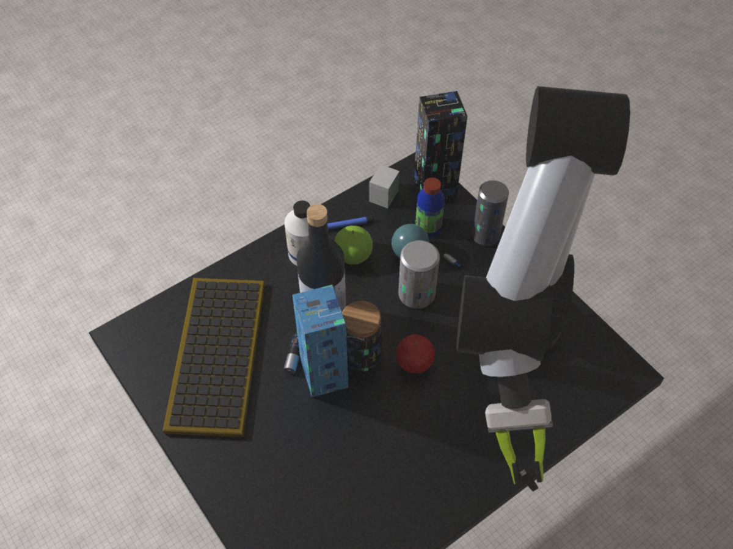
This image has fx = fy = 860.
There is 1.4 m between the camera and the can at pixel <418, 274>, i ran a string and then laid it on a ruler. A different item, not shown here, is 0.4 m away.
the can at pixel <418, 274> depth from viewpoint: 1.4 m.
